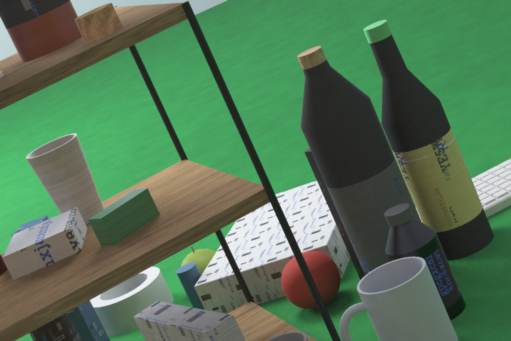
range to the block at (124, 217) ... 137 centimeters
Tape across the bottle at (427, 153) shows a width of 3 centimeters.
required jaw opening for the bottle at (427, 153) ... 3 centimeters
